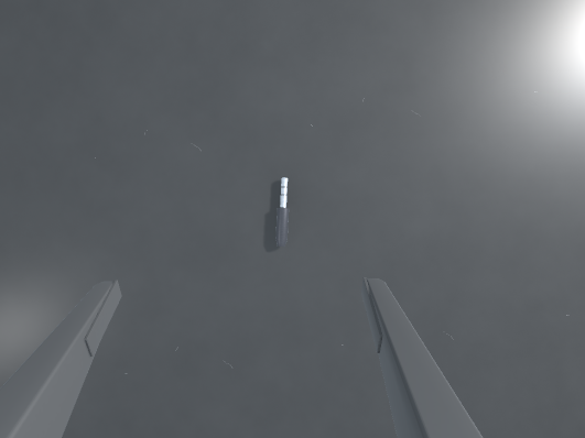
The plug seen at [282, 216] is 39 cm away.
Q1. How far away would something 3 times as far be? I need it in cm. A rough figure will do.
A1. 117 cm.

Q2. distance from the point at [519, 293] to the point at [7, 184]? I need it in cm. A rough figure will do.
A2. About 52 cm.

